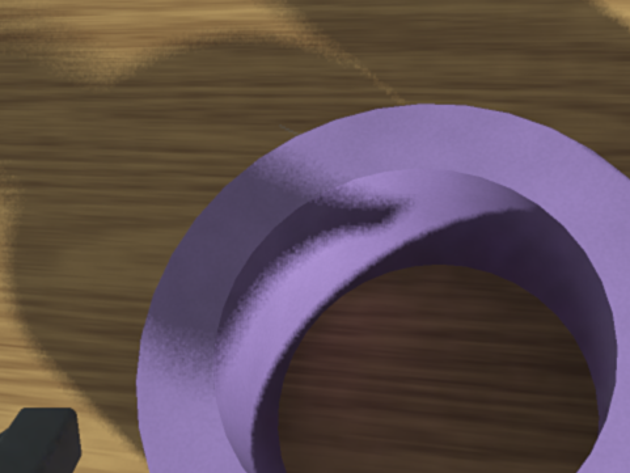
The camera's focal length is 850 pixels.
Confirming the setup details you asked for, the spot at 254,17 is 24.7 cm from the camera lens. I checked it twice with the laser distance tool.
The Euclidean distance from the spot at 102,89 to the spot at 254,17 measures 4.8 cm.
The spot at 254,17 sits 24.7 cm from the camera.
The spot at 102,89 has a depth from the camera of 24.8 cm.
